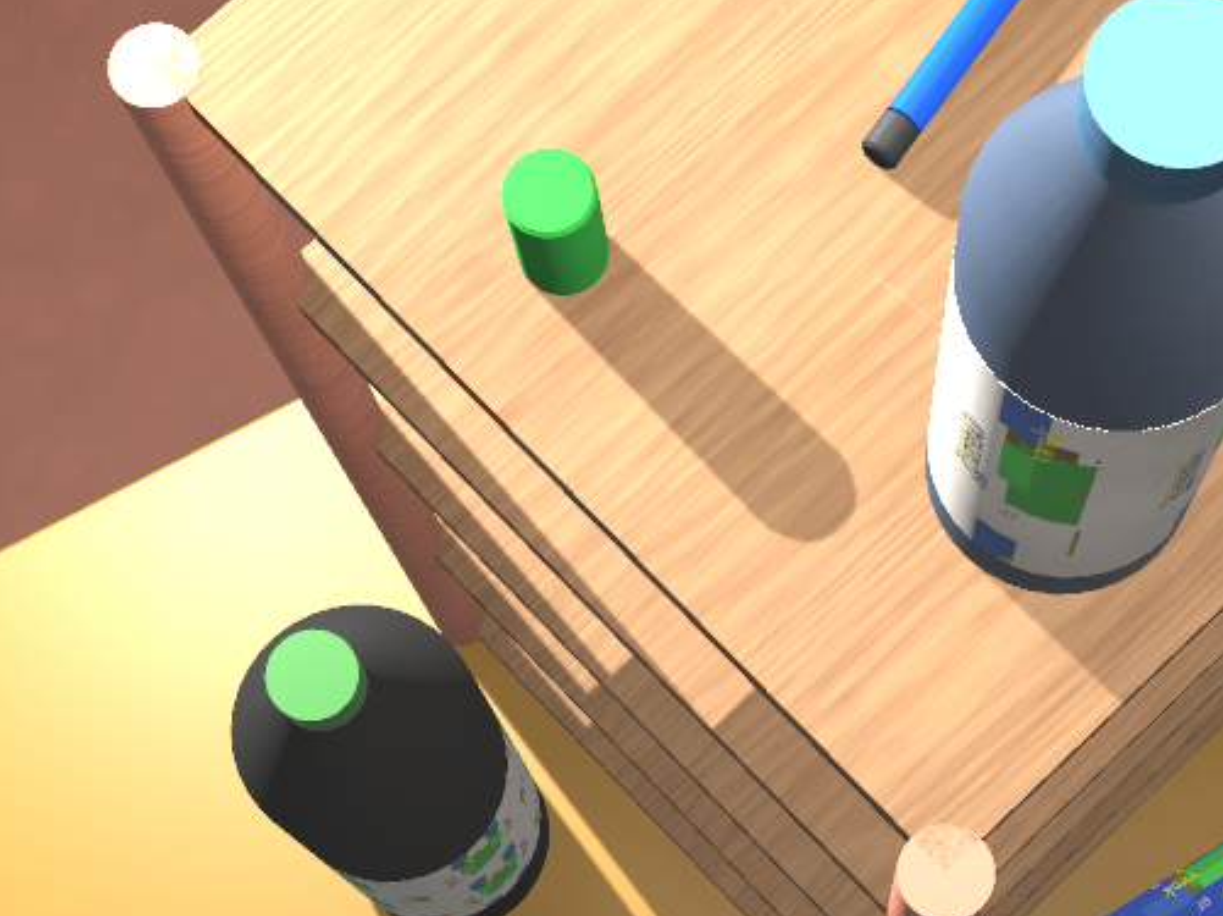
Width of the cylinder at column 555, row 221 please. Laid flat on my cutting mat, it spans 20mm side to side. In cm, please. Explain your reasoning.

Real size ≈ 2.0 cm, as given
So the width is 2.0 cm.
